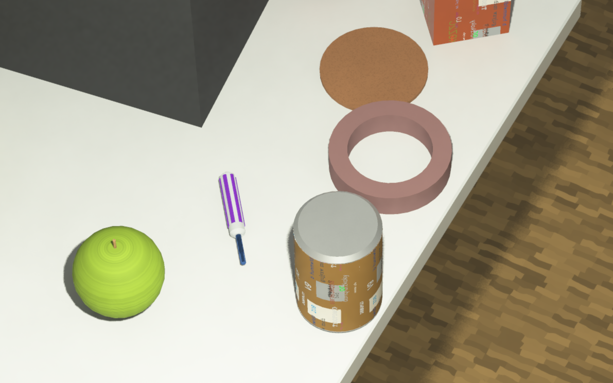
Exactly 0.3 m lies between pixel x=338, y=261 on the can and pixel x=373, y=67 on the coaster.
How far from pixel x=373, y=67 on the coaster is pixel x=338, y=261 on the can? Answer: Based on your figure, 0.3 m.
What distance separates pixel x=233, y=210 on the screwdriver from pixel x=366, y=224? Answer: I get 0.17 m.
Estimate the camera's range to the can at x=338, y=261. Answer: 1.98 m.
